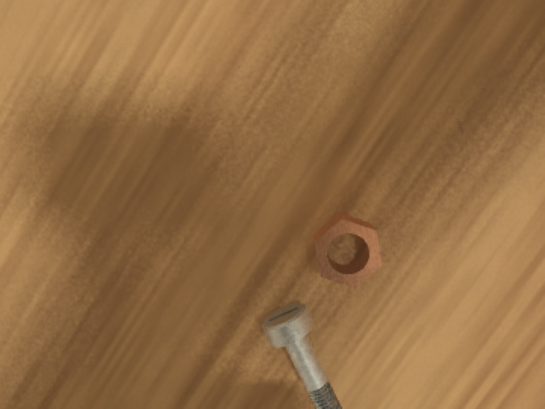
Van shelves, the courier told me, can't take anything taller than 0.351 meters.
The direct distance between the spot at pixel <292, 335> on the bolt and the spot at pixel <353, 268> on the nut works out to 0.028 meters.
